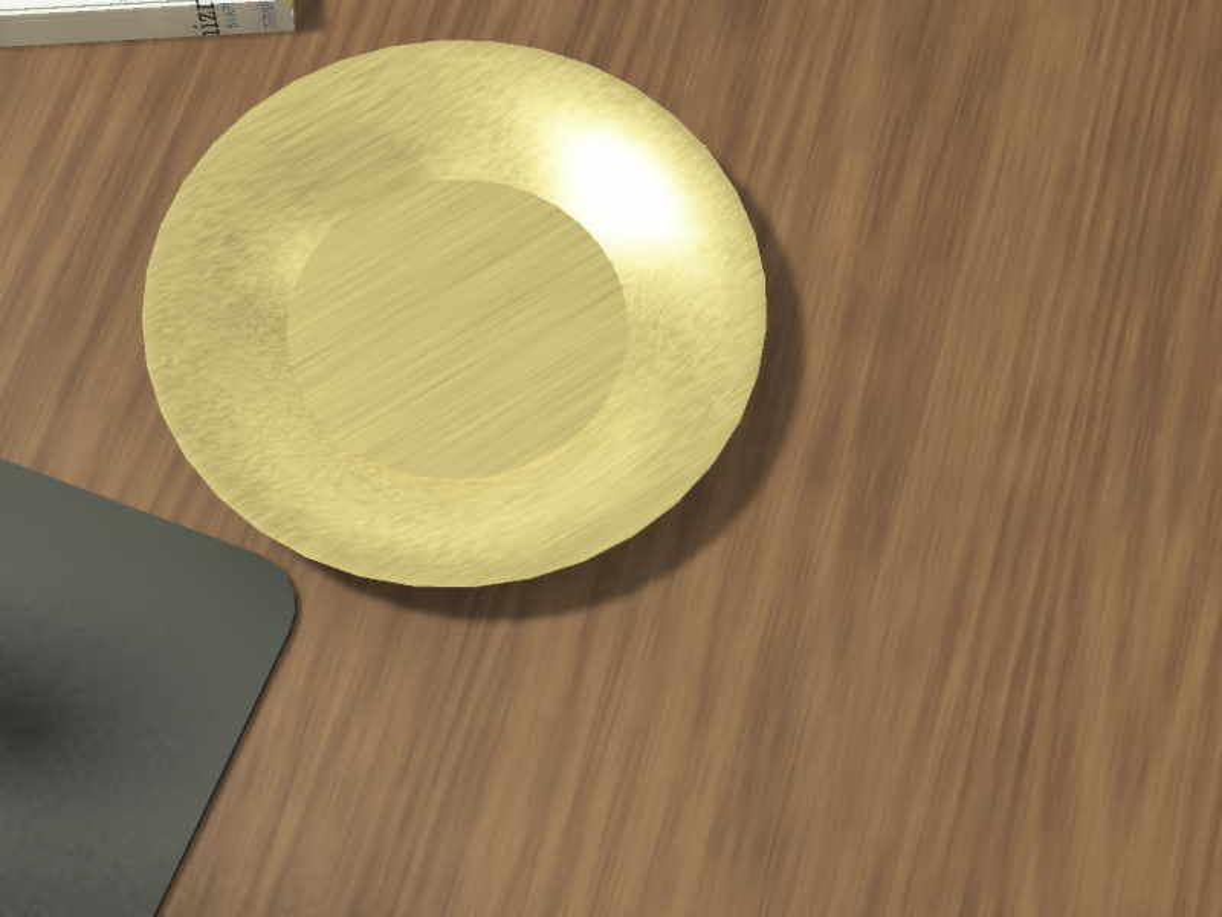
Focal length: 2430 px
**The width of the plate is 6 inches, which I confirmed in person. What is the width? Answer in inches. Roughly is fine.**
6 inches

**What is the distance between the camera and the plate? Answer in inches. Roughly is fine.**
24 inches

